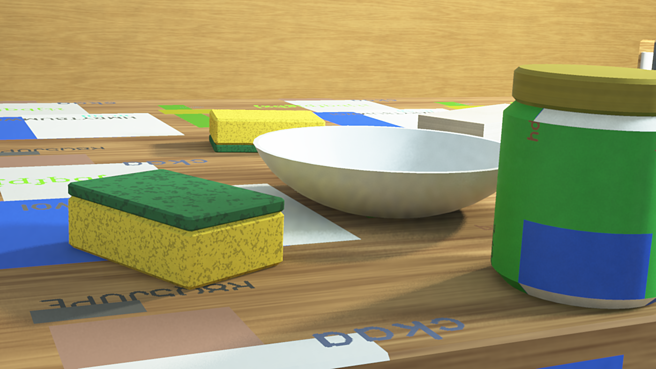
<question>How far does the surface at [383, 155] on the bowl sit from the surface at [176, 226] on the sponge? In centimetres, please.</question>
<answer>25.9 cm</answer>
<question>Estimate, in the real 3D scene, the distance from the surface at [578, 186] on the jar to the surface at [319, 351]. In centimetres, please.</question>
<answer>12.6 cm</answer>
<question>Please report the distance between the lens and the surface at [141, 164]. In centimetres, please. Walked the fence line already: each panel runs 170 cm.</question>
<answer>62.9 cm</answer>
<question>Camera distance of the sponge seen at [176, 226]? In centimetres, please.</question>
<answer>36.5 cm</answer>
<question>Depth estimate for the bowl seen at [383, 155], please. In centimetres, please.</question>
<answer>60.1 cm</answer>
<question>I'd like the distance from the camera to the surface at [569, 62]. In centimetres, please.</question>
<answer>360.1 cm</answer>
